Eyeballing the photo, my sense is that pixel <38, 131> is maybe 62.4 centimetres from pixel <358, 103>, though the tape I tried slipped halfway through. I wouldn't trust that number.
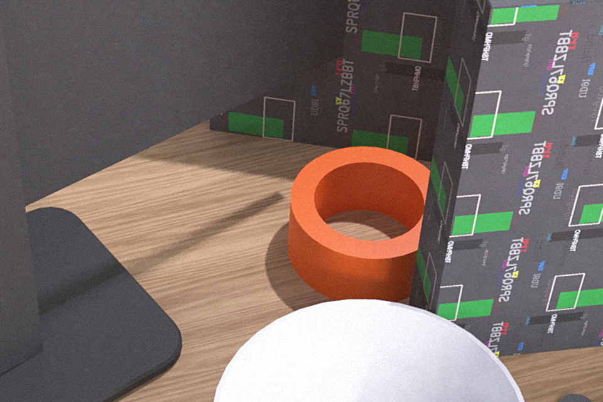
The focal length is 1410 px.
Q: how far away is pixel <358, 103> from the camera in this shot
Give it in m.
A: 1.034m.
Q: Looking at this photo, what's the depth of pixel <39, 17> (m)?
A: 0.77m.
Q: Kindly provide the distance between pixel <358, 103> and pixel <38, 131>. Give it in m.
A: 0.29m.
